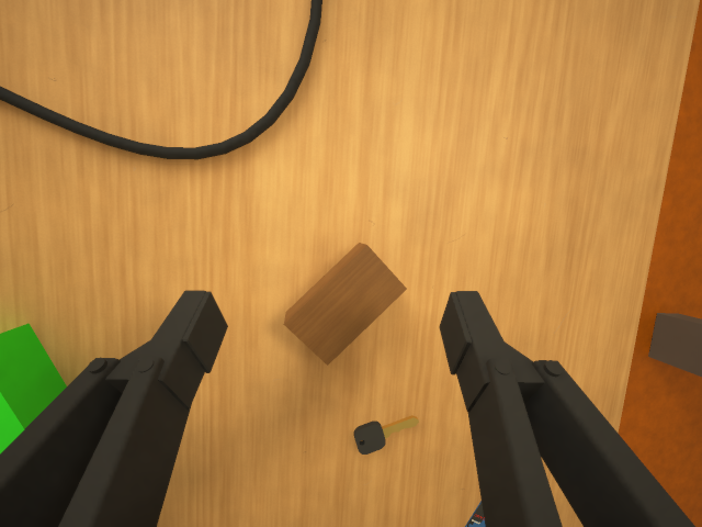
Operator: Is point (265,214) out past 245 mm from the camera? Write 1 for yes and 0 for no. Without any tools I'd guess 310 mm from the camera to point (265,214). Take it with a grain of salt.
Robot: 0
